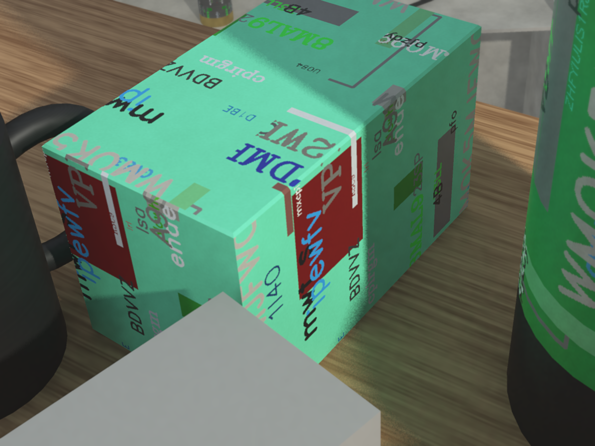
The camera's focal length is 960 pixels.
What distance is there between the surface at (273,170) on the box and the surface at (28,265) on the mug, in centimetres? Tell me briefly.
Around 8 centimeters, point to point.
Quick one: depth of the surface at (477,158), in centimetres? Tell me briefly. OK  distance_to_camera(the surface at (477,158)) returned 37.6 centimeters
The camera is 37.6 centimeters from the surface at (477,158).
